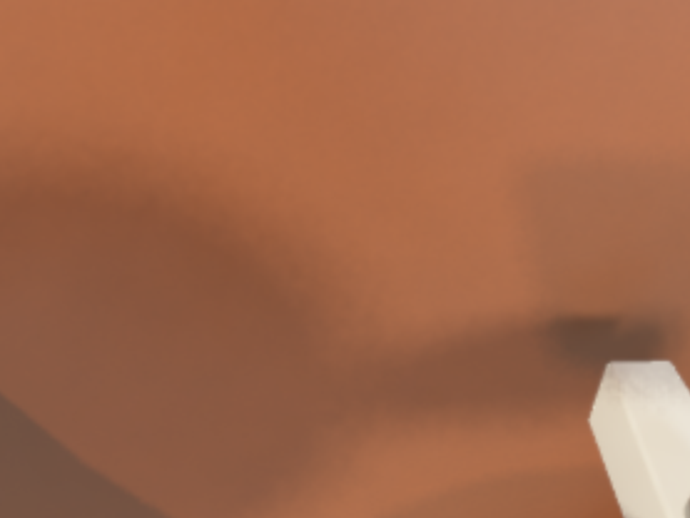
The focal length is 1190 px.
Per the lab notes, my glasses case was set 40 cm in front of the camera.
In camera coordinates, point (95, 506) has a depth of 17.6 cm.
